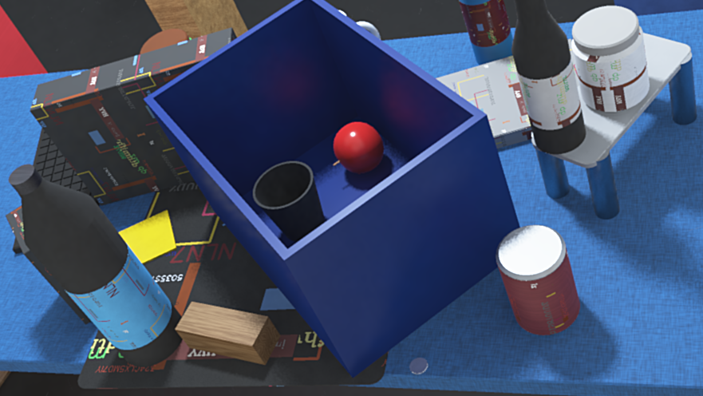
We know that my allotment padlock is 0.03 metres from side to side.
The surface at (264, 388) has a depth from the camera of 2.05 metres.
